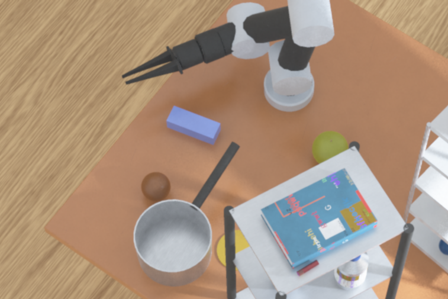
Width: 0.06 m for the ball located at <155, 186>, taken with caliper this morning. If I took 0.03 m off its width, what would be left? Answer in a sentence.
That comes to 0.03 m.
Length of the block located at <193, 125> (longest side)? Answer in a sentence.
It's 0.11 m long.
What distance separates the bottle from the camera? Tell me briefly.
2.61 m from the camera.
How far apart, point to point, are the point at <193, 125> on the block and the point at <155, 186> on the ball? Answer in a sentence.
I get 0.18 m.
